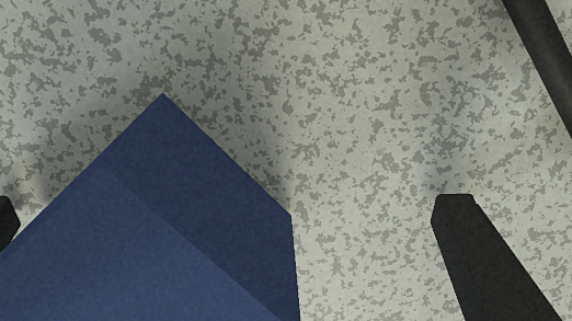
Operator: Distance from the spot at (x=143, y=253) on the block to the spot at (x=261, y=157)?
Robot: 0.037 m
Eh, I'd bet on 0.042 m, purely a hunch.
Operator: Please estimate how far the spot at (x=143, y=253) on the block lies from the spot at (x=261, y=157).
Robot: 0.037 m
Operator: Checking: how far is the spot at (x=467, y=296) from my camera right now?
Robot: 0.076 m
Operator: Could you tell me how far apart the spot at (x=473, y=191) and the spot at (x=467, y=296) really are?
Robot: 0.028 m
